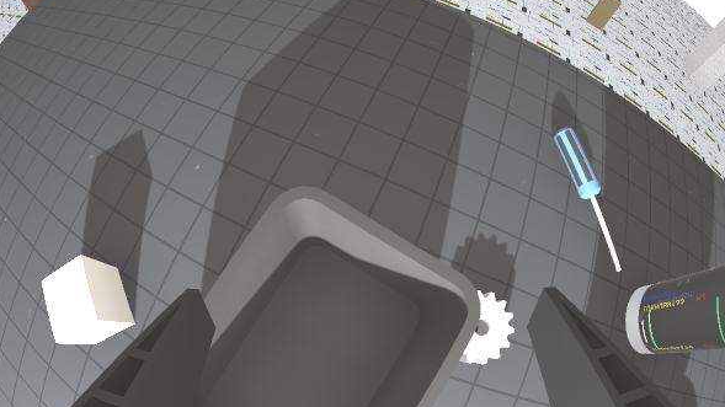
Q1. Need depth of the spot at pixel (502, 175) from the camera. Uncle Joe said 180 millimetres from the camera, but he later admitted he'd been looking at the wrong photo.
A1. The range from the camera to the spot at pixel (502, 175) is 235 millimetres.

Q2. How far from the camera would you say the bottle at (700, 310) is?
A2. The bottle at (700, 310) is at a depth of 129 millimetres.

